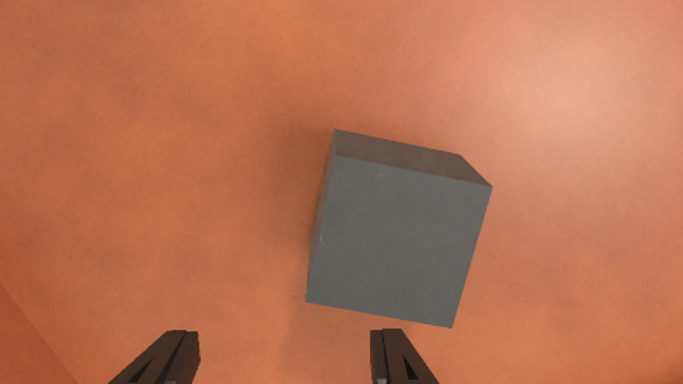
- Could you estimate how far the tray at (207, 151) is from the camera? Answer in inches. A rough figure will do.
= 9
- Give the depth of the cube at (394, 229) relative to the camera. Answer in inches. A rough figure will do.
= 7
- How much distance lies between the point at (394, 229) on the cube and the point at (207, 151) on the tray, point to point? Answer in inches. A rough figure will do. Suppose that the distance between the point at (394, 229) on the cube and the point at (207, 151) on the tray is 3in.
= 3
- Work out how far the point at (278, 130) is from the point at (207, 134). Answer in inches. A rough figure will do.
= 1
